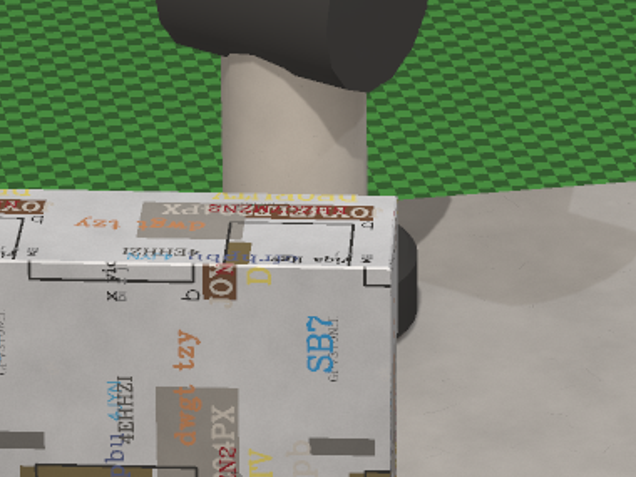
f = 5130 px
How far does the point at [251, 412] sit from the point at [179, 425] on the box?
0.03 meters
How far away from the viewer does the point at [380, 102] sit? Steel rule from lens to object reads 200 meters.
It looks closer to 4.4 meters, so I'd double-check that 200 meters.
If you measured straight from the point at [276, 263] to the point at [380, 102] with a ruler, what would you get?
2.51 meters
